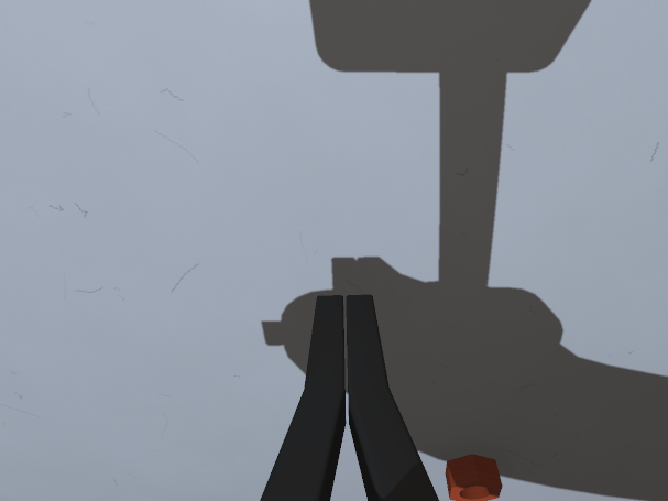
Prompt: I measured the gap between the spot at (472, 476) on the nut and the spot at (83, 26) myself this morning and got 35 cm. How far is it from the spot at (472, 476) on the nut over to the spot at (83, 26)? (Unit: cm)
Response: Straight line: 35 cm.

